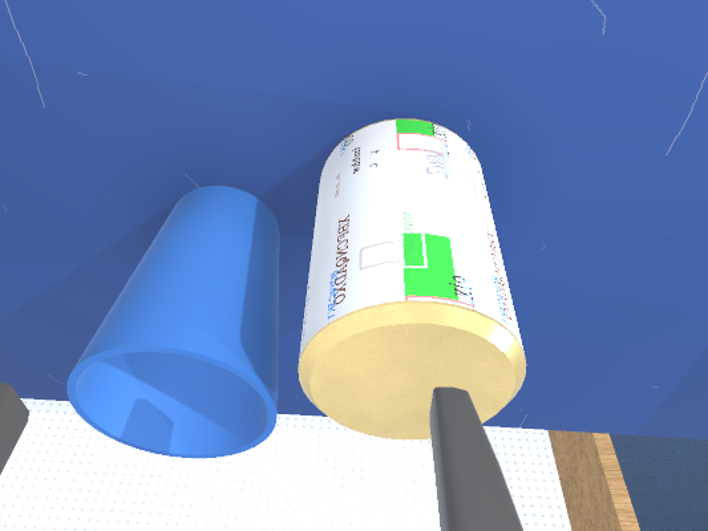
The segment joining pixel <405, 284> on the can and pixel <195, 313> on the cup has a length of 8cm.
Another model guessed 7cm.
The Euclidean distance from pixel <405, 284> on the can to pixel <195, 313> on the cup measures 8cm.
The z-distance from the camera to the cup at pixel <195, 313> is 20cm.
